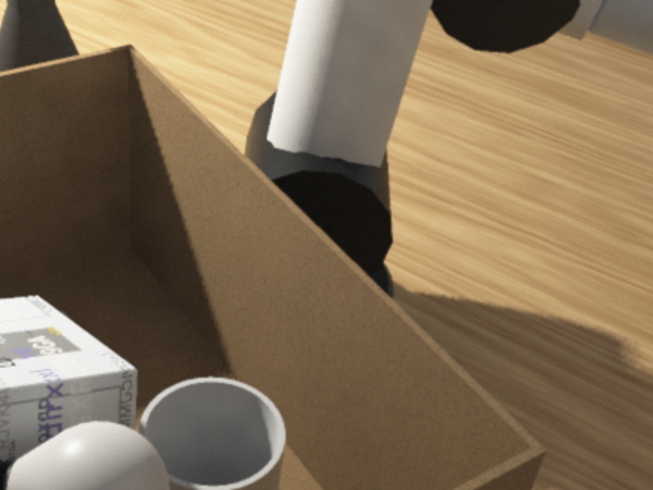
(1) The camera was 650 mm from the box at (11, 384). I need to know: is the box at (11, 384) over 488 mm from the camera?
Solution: Yes
